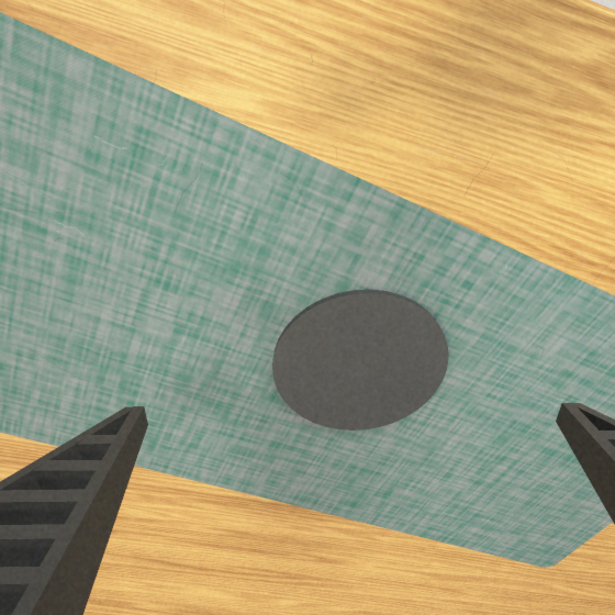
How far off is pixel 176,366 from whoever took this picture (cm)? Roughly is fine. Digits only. 26
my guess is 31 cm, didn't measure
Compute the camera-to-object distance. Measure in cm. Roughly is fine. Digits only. 26
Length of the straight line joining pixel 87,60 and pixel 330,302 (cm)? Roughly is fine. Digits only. 14
